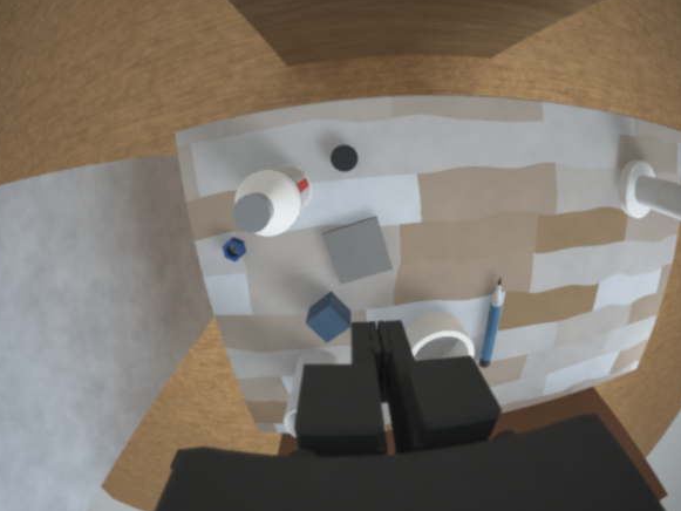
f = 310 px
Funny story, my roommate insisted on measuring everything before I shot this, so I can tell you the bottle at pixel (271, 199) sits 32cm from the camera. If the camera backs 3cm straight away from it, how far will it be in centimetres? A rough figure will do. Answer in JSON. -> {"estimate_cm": 35}
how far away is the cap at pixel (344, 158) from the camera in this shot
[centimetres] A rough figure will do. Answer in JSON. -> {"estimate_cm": 44}
